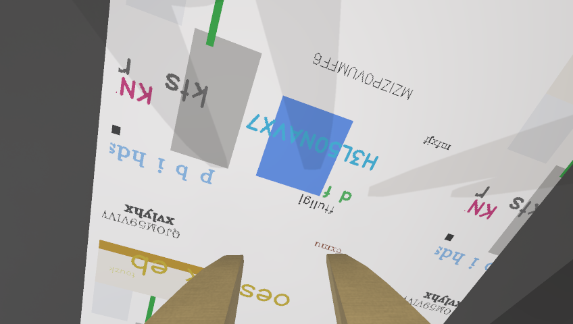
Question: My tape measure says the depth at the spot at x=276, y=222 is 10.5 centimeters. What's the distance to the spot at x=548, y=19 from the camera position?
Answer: 7.8 centimeters.

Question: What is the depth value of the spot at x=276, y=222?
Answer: That's given as 10.5 centimeters.

